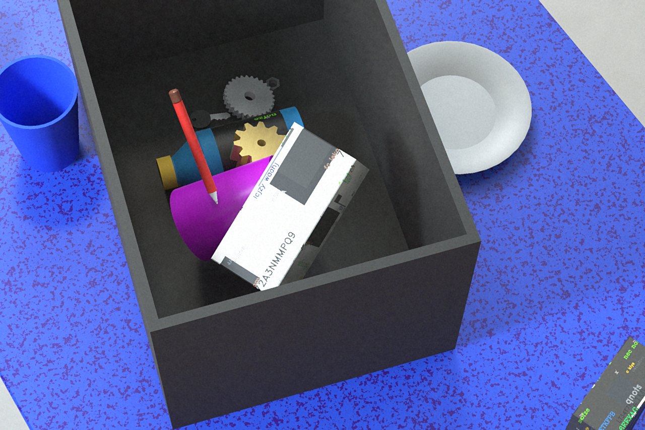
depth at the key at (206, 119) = 1436 mm
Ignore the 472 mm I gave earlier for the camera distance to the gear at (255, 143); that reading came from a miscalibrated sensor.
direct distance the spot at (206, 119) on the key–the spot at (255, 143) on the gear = 123 mm
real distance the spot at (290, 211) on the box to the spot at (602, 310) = 334 mm
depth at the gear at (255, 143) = 1329 mm
